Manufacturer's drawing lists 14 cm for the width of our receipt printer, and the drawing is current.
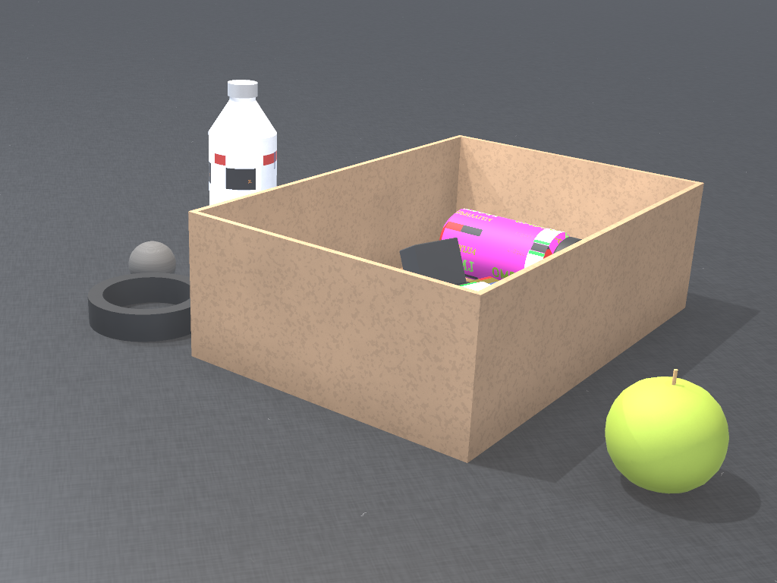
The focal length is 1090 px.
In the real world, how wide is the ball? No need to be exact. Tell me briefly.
Looks like 4 cm.
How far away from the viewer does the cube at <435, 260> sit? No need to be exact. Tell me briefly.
About 91 cm.
